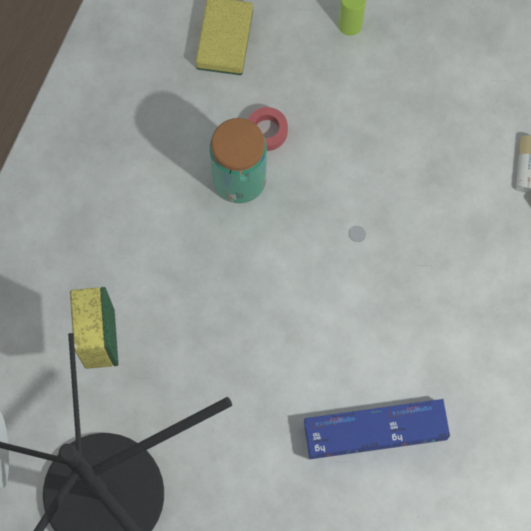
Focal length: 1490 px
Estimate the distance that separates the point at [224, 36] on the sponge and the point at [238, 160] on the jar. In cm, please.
~24 centimetres.

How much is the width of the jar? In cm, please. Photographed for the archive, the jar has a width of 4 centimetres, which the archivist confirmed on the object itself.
4 centimetres.

